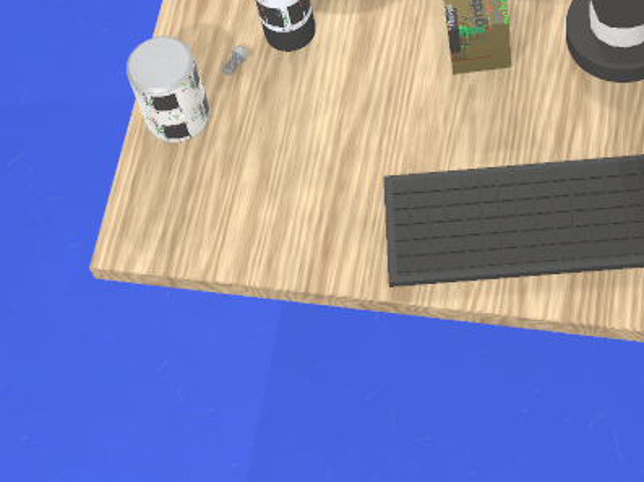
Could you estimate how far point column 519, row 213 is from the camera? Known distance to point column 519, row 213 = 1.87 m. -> 1.87 m.
